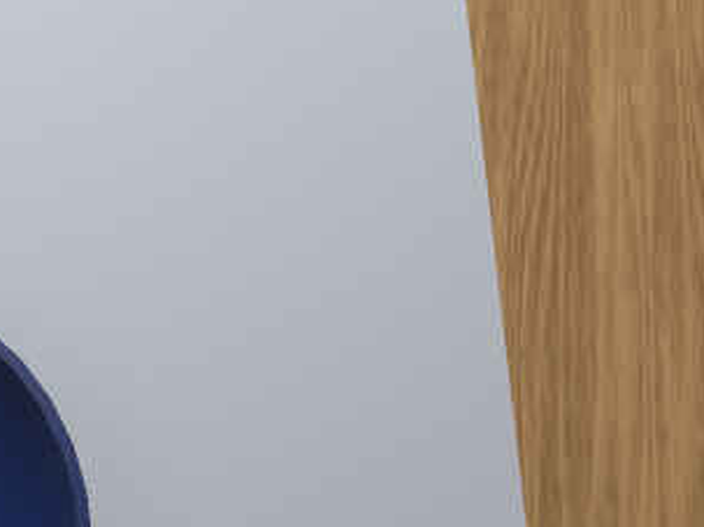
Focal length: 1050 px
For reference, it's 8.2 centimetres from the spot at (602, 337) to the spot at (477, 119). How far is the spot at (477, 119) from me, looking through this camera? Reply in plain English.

Measured from the camera, the spot at (477, 119) is 35.9 centimetres away.

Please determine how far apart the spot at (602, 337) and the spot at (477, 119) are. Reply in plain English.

Measured in 3D, the distance from the spot at (602, 337) to the spot at (477, 119) is 8.2 centimetres.

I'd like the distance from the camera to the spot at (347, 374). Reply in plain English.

The distance between the lens and the spot at (347, 374) is 32.5 centimetres.

